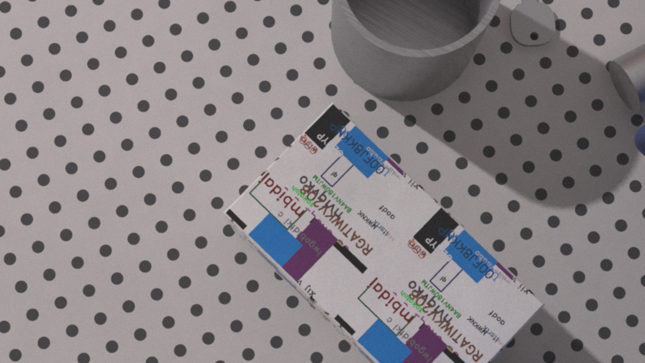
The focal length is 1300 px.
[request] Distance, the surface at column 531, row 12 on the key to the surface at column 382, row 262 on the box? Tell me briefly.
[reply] Approximately 6.3 inches.
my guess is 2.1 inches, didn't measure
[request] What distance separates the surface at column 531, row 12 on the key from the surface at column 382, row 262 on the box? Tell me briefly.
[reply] Around 6.3 inches, point to point.
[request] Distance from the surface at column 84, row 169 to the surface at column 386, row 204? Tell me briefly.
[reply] 6.2 inches or so.
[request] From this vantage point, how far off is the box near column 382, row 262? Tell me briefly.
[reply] 20.6 inches.
